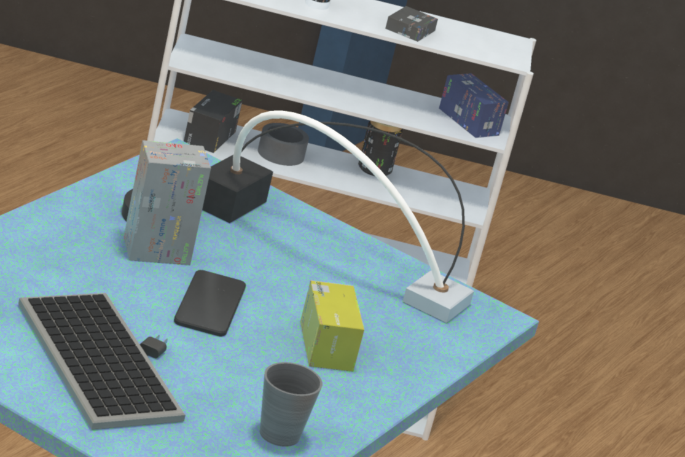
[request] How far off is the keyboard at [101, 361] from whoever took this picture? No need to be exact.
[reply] approx. 2.8 m
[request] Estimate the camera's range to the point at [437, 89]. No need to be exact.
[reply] approx. 5.7 m
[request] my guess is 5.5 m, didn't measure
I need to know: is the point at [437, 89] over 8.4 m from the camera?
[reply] no
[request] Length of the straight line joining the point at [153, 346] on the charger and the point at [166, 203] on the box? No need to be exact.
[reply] approx. 0.3 m
